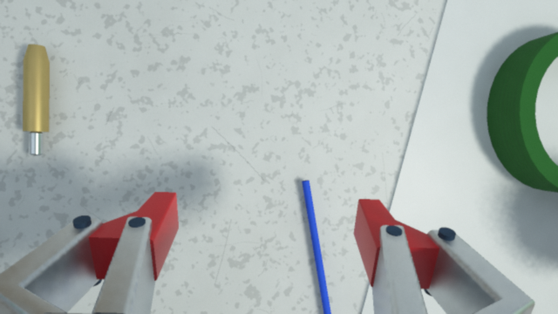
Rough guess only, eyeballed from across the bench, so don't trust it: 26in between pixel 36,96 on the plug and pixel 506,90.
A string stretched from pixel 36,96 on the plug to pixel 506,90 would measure 9in.
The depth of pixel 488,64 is 9in.
